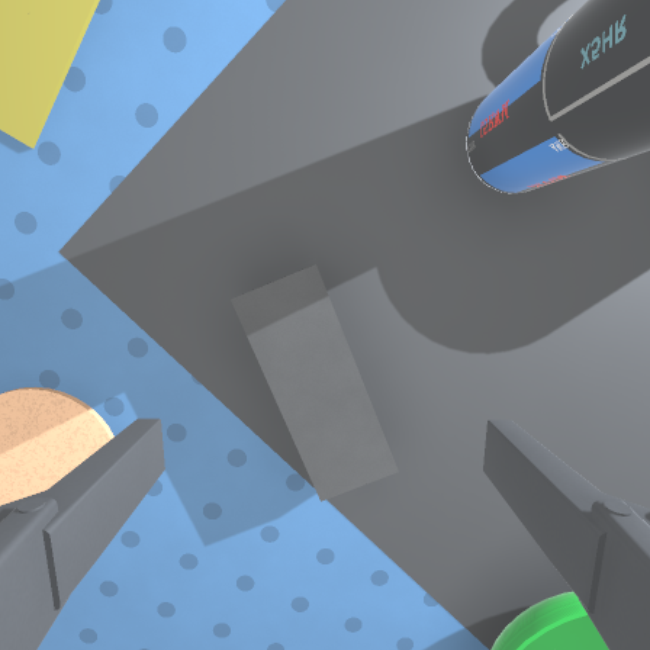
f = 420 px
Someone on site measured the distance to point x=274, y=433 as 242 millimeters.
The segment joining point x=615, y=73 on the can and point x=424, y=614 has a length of 297 millimeters.
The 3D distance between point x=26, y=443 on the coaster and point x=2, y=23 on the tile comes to 215 millimeters.
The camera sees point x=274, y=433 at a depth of 242 millimeters.
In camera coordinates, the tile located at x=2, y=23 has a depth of 205 millimeters.
